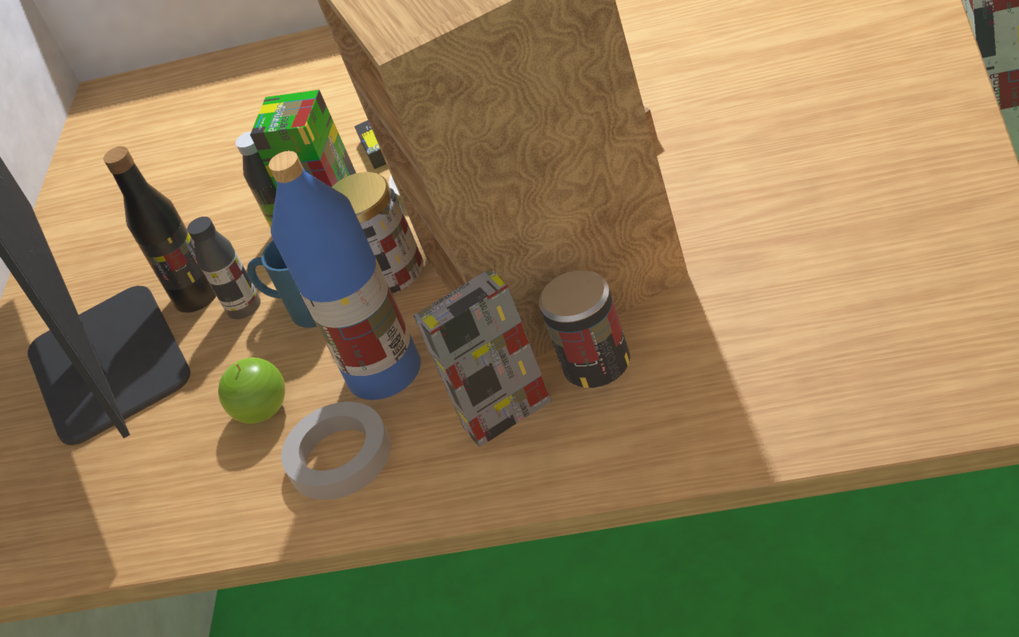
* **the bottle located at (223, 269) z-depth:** 1.82 metres
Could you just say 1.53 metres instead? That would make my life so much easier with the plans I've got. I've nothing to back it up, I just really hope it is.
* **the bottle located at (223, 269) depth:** 1.82 metres
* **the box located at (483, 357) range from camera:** 1.55 metres
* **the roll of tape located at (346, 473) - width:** 0.11 metres
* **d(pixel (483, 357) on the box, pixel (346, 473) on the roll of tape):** 0.2 metres
